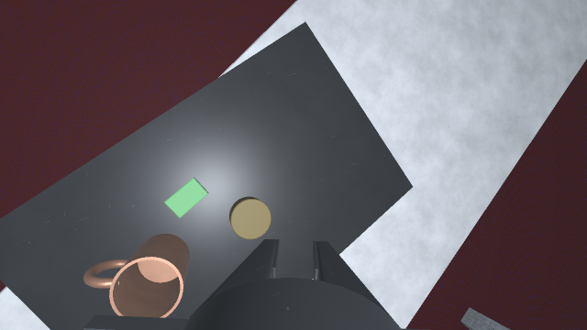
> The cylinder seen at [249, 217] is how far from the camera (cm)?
39.6 cm.
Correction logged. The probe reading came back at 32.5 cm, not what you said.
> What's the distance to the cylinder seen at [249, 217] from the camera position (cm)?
32.5 cm.
